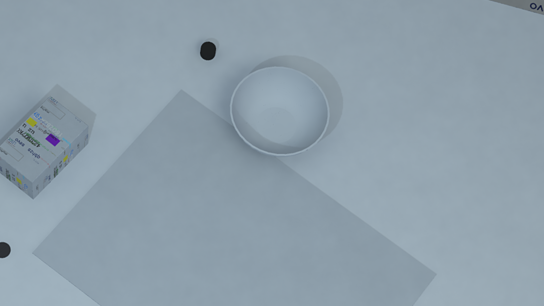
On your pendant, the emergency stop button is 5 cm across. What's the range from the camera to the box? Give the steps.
Physical size: about 13.9 cm
Edge pixels: (9, 179), (73, 114)
Size in pixels = sqrt((73 - 9)^2 + (179 - 114)^2) = 91 px
Focal length: about 1600 px
Distance from the camera = focal length * physical size / size in pixels = 1600 * 13.9 / 91 = 244.4 cm
